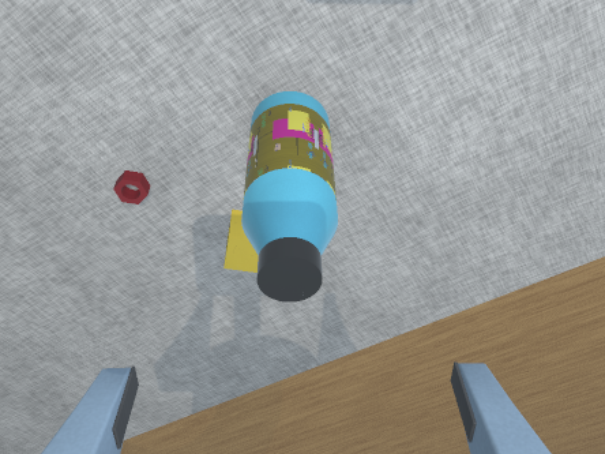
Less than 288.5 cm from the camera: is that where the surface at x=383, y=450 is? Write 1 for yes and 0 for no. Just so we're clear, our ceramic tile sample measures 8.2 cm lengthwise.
1.
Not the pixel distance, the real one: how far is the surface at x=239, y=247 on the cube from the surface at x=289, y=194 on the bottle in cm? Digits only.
12.4
